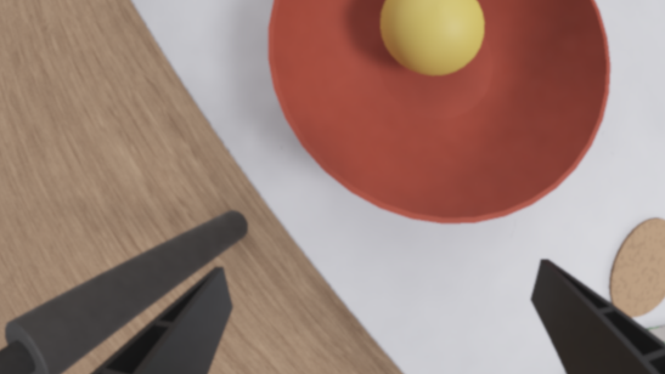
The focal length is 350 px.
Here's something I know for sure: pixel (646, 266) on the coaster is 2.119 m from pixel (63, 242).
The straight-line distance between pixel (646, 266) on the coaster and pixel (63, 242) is 2.119 m.
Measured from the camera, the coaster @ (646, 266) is 0.264 m away.
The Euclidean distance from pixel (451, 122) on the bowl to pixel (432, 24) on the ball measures 0.097 m.
